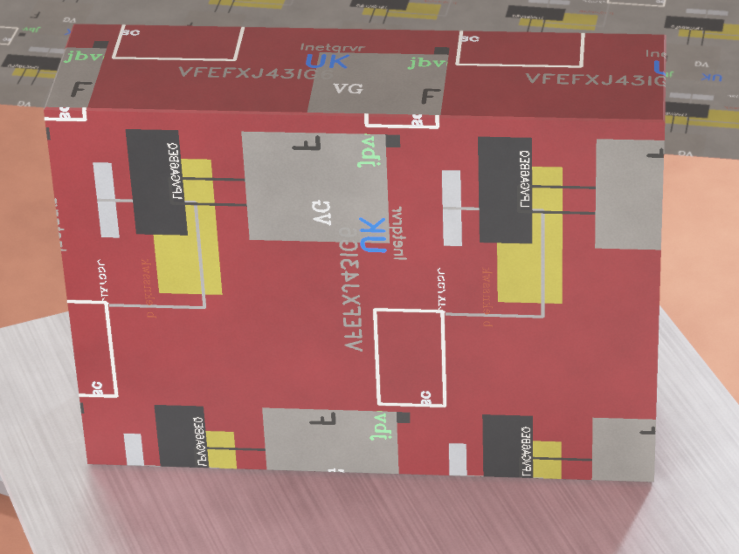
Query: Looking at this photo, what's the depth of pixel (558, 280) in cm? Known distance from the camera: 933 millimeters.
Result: 93.3 cm
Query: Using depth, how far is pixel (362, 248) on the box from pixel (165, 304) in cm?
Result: Around 7.4 cm
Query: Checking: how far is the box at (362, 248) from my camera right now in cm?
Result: Around 93.3 cm
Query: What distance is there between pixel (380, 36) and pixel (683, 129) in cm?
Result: Around 195.9 cm
